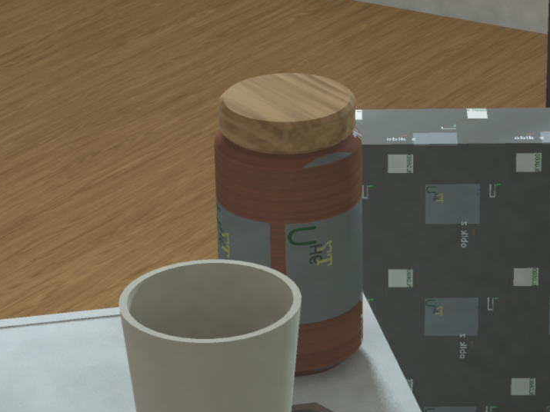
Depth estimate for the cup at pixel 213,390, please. The camera is 938 millimetres from the cup at pixel 213,390.
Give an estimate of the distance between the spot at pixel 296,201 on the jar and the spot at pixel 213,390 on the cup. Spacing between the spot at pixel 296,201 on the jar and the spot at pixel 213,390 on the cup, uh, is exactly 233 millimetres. 233 millimetres
